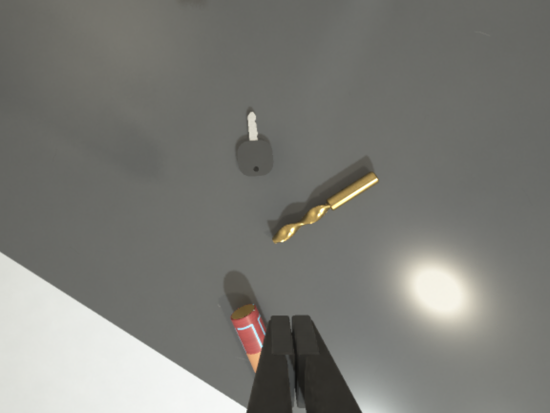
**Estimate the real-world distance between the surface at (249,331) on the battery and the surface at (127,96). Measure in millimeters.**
193 mm

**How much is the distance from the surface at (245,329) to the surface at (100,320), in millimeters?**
1154 mm

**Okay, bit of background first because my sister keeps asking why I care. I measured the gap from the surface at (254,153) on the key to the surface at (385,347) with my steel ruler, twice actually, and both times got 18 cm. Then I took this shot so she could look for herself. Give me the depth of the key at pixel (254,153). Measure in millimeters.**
235 mm

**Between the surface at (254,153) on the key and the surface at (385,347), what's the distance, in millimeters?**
180 mm

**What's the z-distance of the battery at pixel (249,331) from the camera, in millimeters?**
238 mm

